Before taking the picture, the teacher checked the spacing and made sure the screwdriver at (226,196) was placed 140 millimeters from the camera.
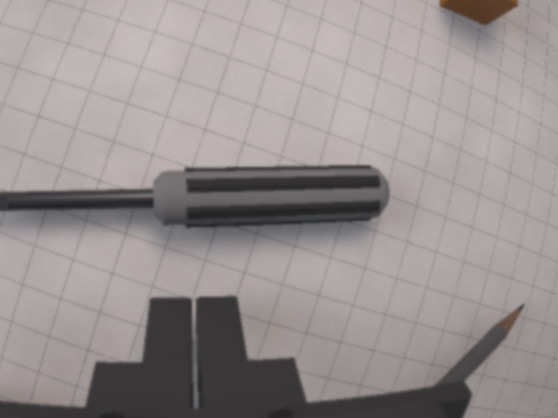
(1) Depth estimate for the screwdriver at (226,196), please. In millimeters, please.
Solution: 140 millimeters from the camera.
